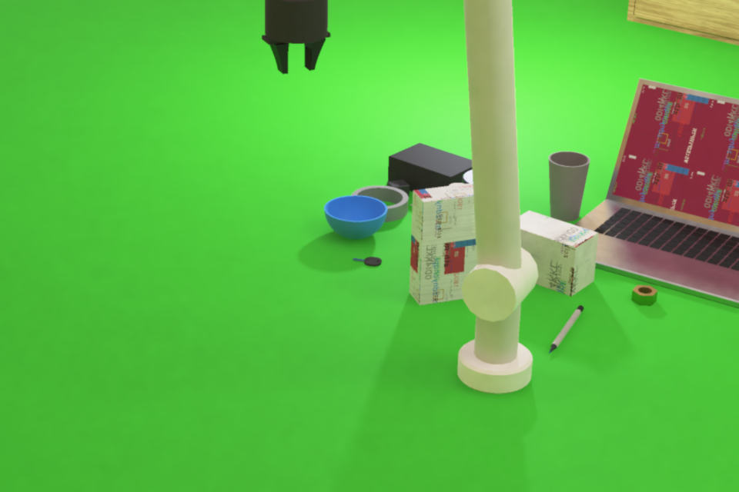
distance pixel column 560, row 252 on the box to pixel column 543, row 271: 5 cm
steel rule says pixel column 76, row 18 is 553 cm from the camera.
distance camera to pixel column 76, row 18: 553 cm
